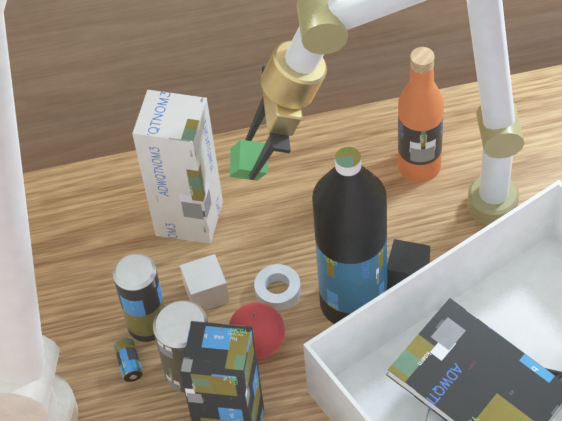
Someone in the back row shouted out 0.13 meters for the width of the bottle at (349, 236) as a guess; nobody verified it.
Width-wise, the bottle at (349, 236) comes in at 0.09 meters.
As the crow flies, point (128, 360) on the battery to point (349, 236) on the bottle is 0.34 meters.
